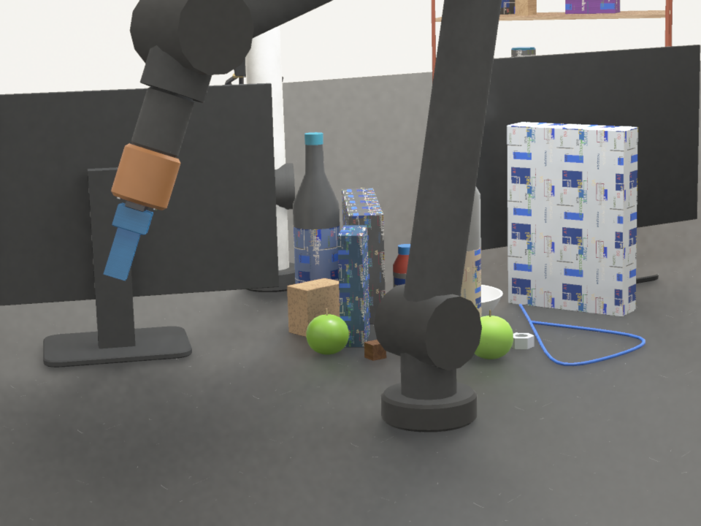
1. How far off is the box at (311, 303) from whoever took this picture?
Somewhere near 7.6 feet.
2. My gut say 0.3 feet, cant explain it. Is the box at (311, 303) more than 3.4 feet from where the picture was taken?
Yes
